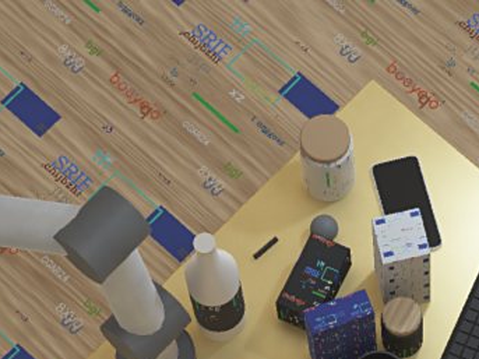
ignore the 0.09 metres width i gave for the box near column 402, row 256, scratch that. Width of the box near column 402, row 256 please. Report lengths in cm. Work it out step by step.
Depth ≈ 372.4 cm
Edge pixels: (375, 259), (429, 255)
Span in pixels = √((429 − 375)² + (259 − 255)²) = 54 px
Focal length ≈ 2620 px
True span = depth × span in pixels / focal length = 372.4 × 54 / 2620 = 7.7 cm
